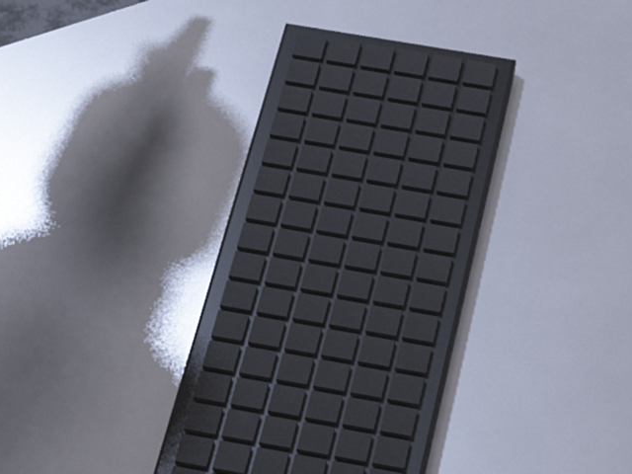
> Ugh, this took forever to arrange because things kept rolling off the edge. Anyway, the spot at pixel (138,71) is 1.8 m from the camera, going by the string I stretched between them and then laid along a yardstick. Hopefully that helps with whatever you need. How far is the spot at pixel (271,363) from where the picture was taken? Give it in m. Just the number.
1.63
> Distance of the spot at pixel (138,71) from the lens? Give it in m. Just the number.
1.8
